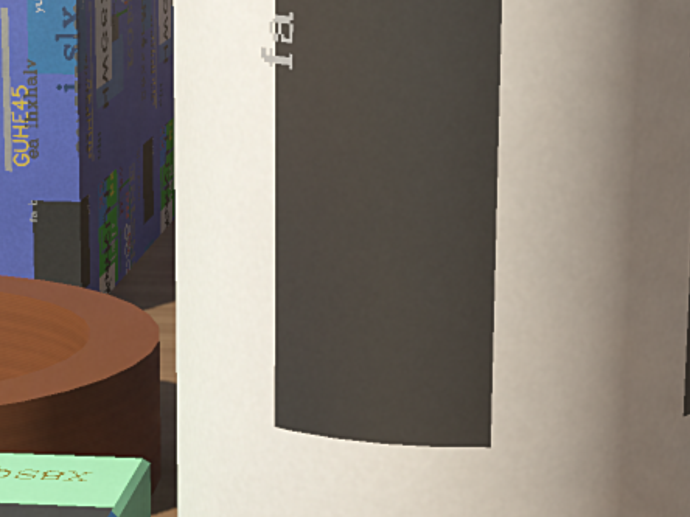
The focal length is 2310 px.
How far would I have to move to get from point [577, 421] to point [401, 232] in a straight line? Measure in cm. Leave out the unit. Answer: 2.3
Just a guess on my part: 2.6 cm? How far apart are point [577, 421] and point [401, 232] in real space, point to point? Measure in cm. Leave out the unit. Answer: 2.3
